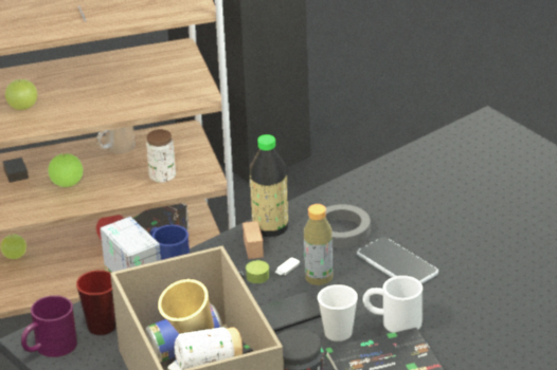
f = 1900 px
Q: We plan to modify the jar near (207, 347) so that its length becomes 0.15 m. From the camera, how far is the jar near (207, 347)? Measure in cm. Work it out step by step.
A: Actual span ≈ 10.6 cm
Edge pixels: (176, 353), (240, 337)
Span in pixels = √((240 - 176)² + (353 - 337)²) = 66 px
Depth = focal length × actual span / span in pixels = 1900 × 10.6 / 66 = 305.2 cm
